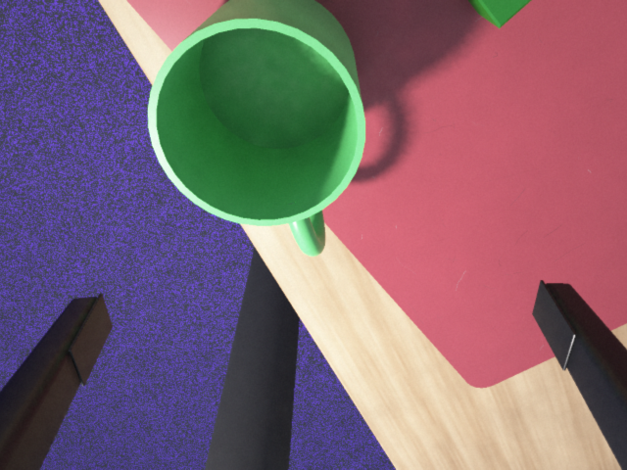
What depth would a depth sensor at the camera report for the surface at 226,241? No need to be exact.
~51 inches
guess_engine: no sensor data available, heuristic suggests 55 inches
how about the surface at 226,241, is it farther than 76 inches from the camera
no
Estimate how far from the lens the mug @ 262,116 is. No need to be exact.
~11 inches
